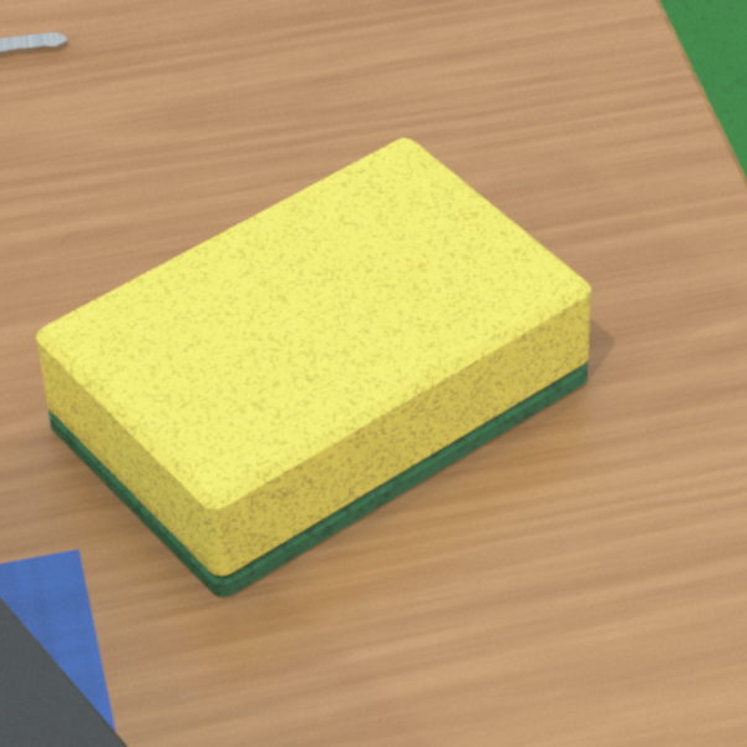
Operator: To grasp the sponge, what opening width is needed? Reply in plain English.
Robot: The sponge has a width of 7.3 centimetres.
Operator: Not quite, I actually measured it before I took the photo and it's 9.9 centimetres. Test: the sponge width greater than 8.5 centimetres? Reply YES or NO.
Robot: YES
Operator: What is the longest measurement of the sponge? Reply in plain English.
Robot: Along its longest axis, the sponge measures 14.9 centimetres.
